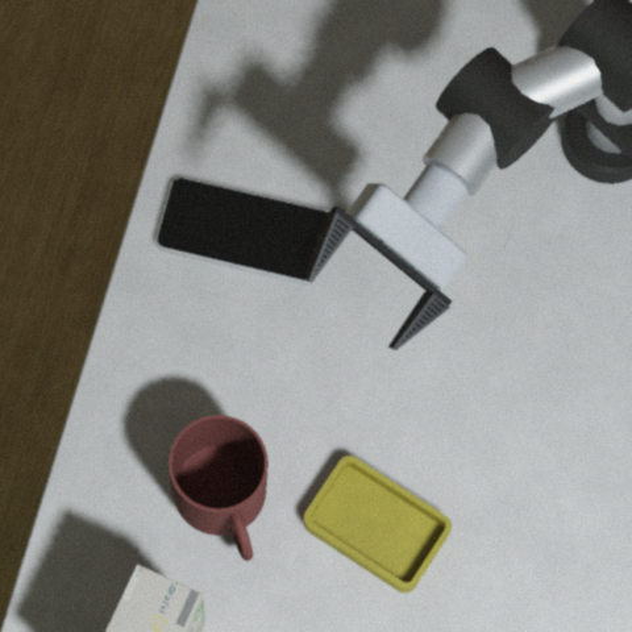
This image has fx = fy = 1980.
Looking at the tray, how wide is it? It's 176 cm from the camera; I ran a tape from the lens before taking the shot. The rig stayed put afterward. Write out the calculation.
Depth ≈ 176.0 cm (from the question)
Edges: (353, 560), (401, 486)
Apparent size = √((401 − 353)² + (560 − 486)²) = 88 px
Real size = depth × apparent size / focal length = 176.0 × 88 / 1980 = 7.8 cm
